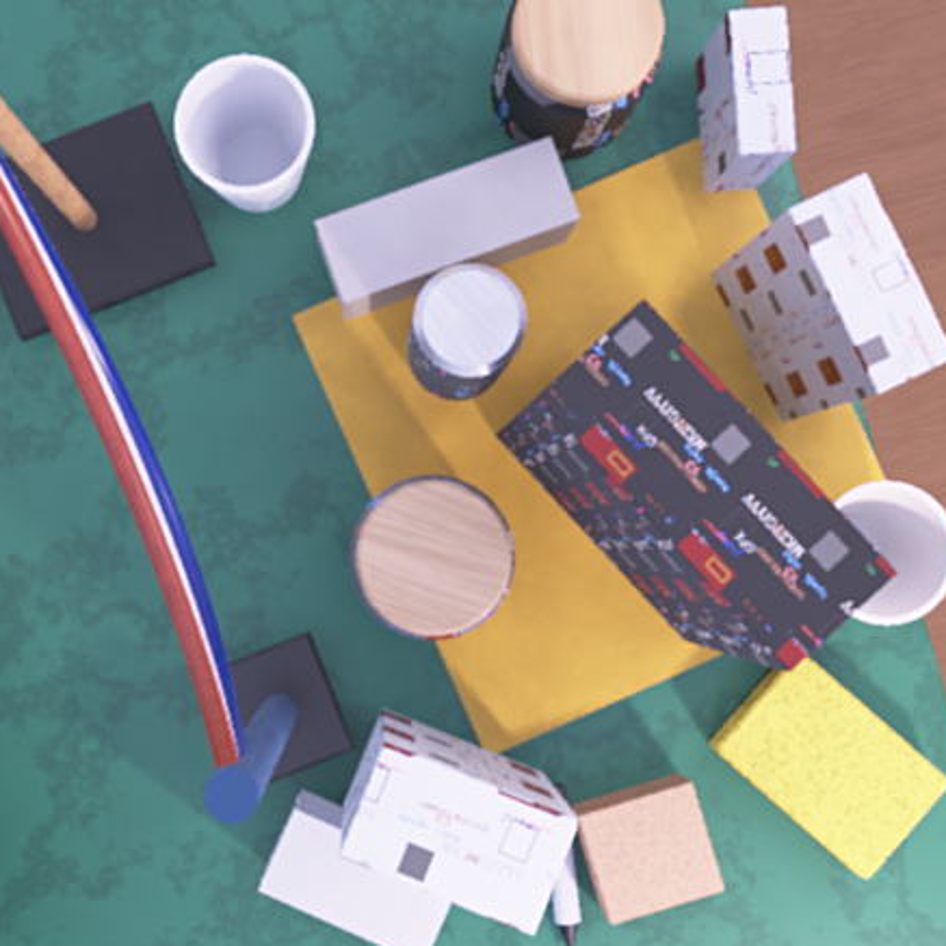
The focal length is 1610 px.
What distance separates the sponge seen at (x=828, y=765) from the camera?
Around 0.849 m.
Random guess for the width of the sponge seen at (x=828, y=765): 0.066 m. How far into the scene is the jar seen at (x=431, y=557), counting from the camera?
Around 0.754 m.
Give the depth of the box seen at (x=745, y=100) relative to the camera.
Around 0.798 m.
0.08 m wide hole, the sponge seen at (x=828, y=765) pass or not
Yes.
